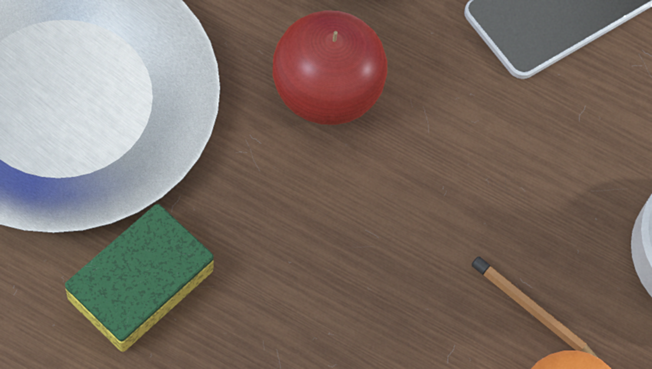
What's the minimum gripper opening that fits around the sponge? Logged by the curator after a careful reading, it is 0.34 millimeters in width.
Roughly 60 millimeters. The 0.34 millimeters figure must have the wrong number or unit.
